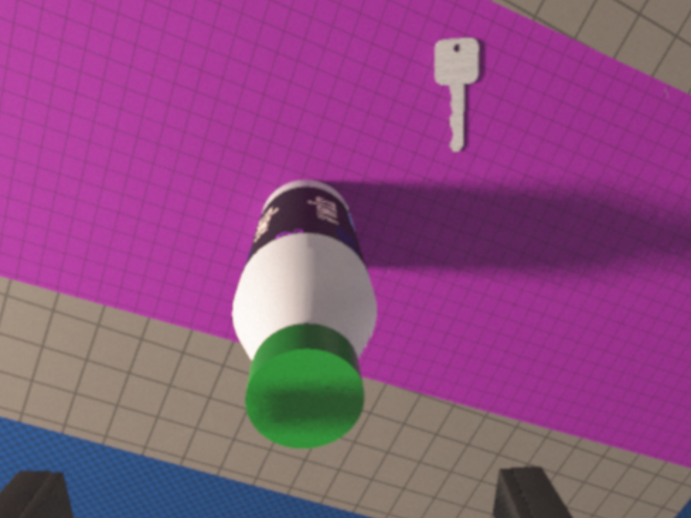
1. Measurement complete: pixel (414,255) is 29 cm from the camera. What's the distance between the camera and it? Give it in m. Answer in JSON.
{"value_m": 0.29}
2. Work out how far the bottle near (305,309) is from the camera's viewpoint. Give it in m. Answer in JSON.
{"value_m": 0.145}
